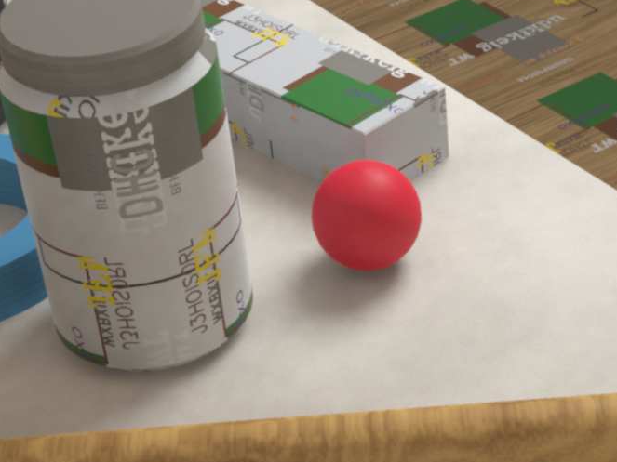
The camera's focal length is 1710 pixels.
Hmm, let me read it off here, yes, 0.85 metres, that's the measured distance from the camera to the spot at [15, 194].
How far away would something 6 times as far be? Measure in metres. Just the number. 5.1
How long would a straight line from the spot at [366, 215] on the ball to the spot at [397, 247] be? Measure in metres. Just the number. 0.02
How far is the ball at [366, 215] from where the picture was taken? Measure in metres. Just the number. 0.75
